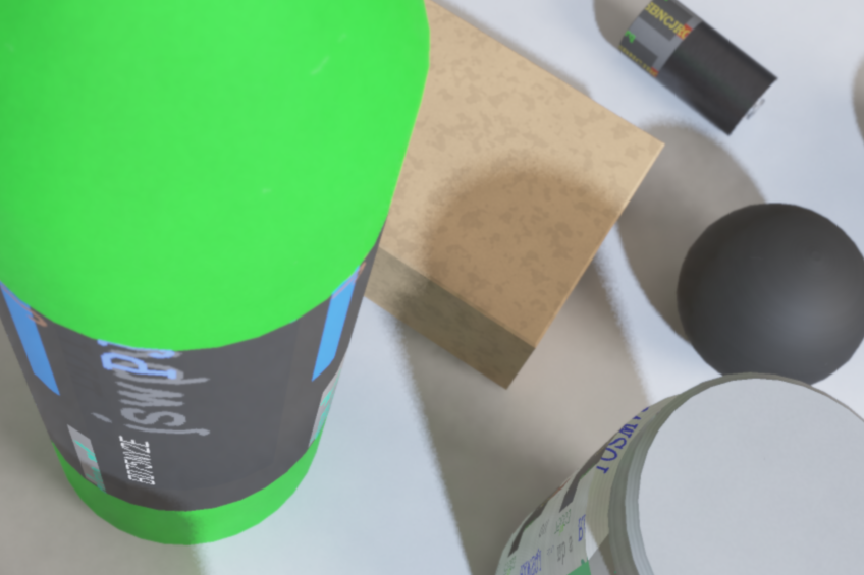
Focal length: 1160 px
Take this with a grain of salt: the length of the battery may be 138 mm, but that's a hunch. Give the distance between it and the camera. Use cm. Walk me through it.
True size ≈ 5.2 cm
Edge pixels: (637, 16), (757, 110)
Apparent size = √((757 - 637)² + (110 - 16)²) = 152 px
Depth = focal length × true size / apparent size = 1160 × 5.2 / 152 = 39.7 cm
